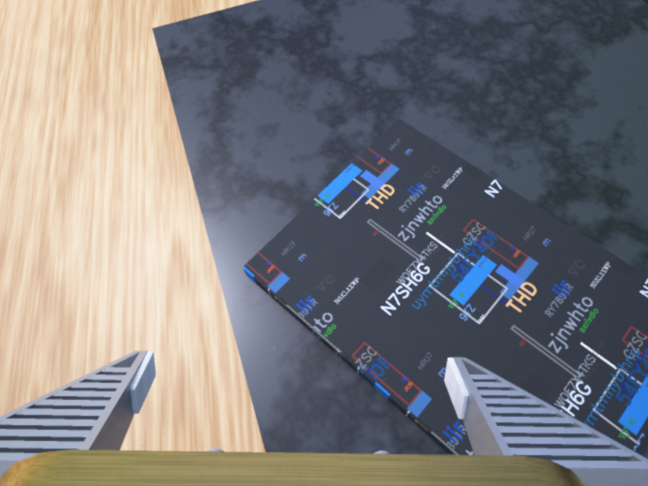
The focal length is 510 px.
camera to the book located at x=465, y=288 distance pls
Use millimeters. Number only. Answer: 259
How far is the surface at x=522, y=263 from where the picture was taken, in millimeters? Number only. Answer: 264
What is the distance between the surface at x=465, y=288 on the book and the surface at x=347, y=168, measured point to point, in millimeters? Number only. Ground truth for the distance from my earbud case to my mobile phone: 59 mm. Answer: 97
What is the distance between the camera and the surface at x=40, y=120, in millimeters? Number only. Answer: 339
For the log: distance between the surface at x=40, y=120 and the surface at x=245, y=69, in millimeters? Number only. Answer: 141
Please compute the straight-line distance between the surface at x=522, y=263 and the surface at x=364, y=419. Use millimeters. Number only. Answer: 114
